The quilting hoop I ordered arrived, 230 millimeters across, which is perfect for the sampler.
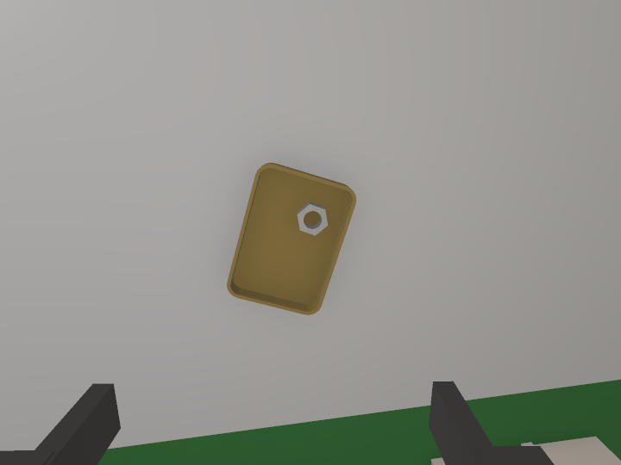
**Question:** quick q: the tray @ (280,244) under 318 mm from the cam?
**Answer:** Yes

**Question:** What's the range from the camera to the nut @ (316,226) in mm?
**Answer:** Around 241 mm

